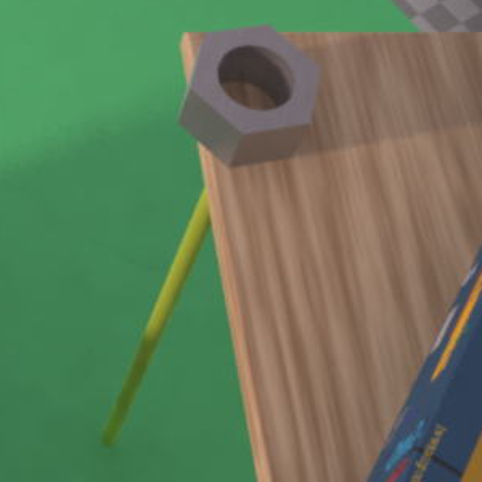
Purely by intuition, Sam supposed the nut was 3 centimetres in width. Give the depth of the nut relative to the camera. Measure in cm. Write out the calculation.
Actual size ≈ 3.2 cm
Opposite edges: (190, 80), (311, 113)
Size in the image = √((311 - 190)² + (113 - 80)²) = 125 px
Focal length ≈ 1280 px
Depth = focal length · actual size / size in the image = 1280 · 3.2 / 125 = 32.8 cm
